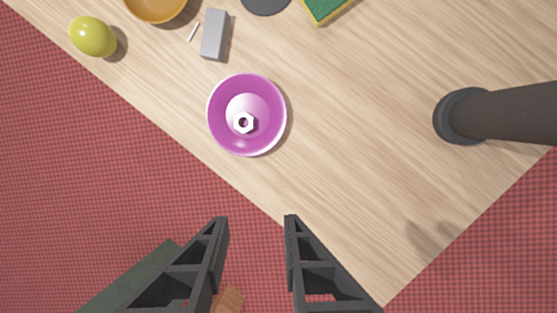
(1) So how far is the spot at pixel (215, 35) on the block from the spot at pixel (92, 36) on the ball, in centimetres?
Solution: about 19.9 centimeters
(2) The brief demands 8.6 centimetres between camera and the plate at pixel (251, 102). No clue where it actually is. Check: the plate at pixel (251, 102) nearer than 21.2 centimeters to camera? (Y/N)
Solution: N
